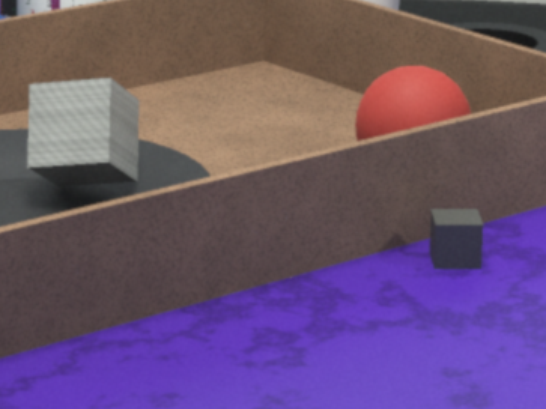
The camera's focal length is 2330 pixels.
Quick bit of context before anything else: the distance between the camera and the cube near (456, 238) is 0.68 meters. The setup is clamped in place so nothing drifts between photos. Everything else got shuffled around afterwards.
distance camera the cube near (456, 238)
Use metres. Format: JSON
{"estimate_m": 0.68}
